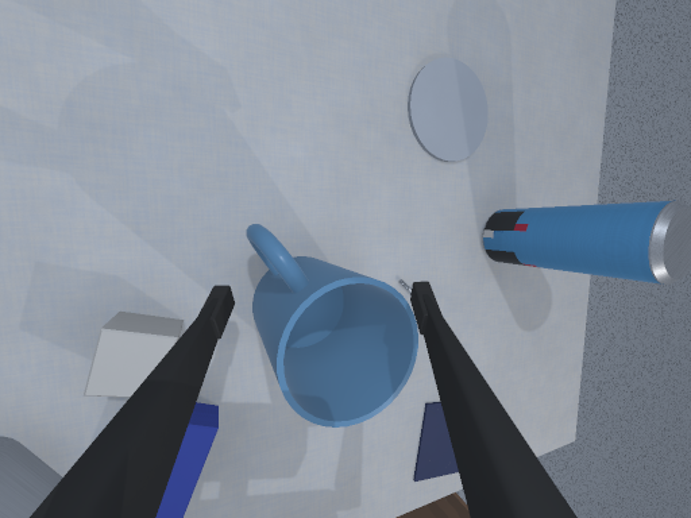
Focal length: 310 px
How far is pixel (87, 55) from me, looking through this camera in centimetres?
Roughly 17.3cm.
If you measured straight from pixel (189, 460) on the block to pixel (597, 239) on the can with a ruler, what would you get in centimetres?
It comes to 30.3cm.
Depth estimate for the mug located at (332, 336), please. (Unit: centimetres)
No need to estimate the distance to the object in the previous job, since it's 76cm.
That's 23.9cm.
